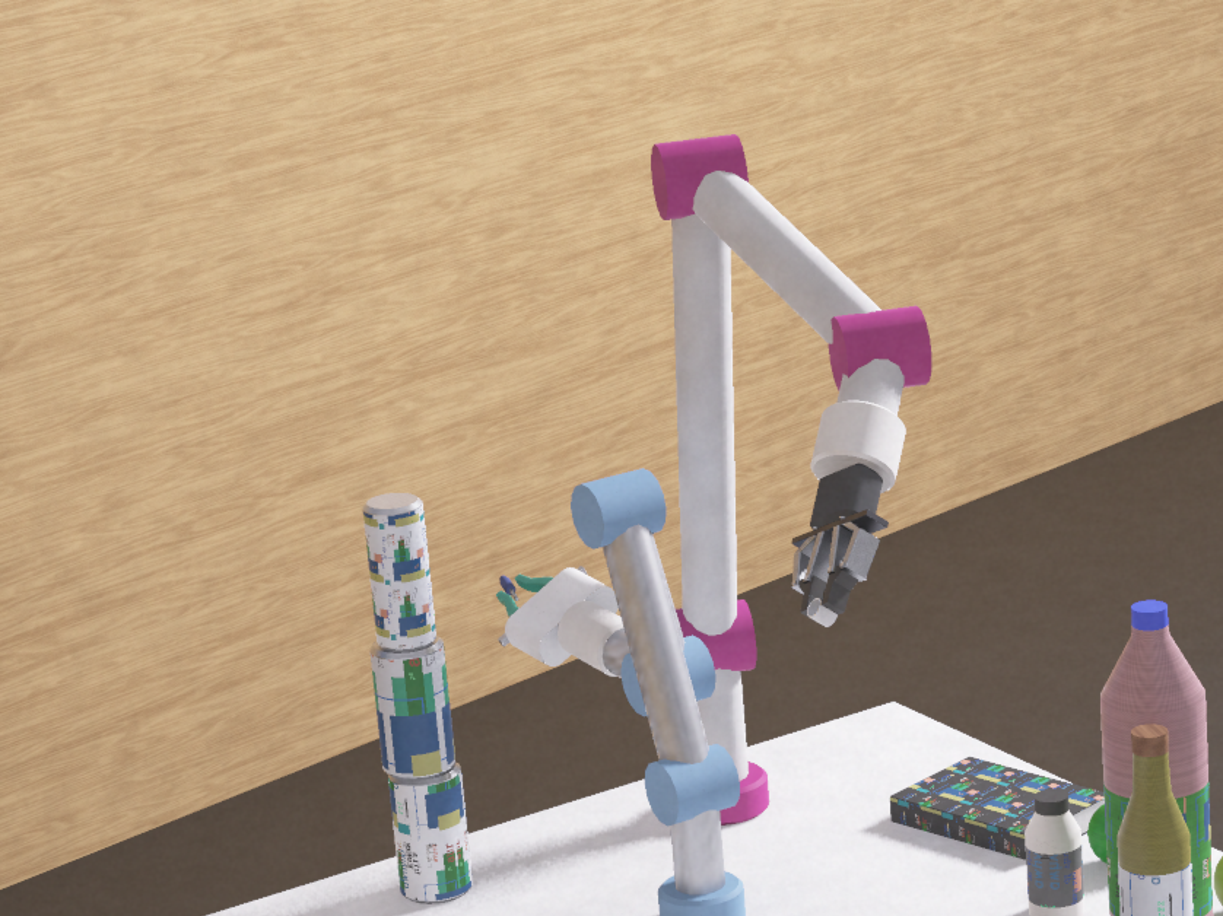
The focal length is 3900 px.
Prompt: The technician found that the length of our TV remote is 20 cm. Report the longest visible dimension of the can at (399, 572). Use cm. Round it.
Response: I make the can at (399, 572) about 14 cm.

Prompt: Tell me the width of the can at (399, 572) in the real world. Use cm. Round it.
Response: Something like 5 cm.

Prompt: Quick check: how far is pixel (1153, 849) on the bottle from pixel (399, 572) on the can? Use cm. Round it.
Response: Estimated: 72 cm.

